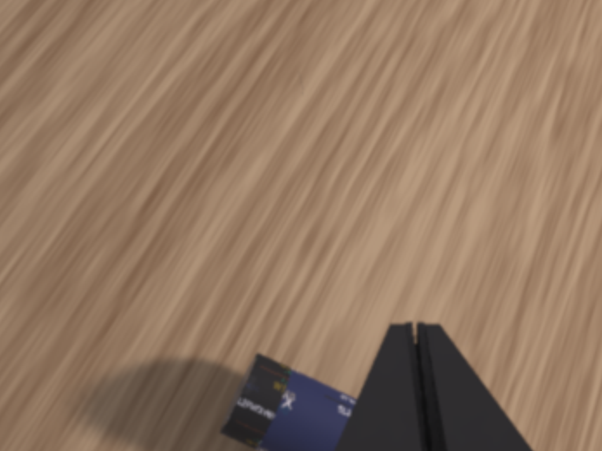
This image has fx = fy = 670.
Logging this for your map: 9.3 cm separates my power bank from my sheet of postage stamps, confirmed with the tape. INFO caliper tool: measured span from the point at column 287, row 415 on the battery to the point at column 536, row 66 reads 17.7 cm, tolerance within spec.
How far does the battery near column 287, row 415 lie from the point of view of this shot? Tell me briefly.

It's 19.4 cm away.

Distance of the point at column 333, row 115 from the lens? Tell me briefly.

Depth: 24.9 cm.

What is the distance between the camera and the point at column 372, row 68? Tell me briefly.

25.7 cm from the camera.

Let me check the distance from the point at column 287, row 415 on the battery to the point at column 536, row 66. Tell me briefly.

17.7 cm, going by the figure you gave.

